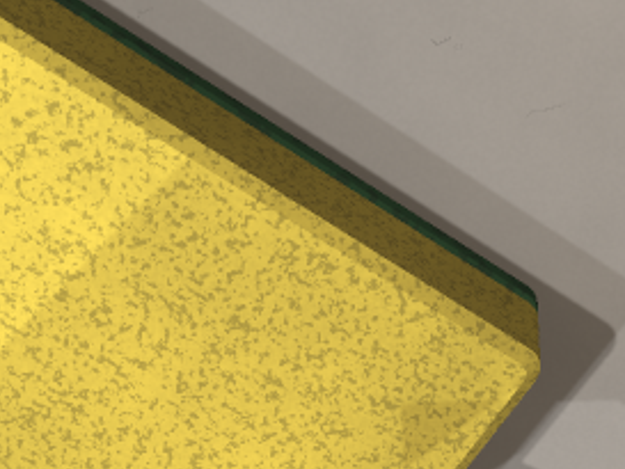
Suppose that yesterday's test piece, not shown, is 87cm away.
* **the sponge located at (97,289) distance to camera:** 16cm.
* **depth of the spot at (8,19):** 15cm.
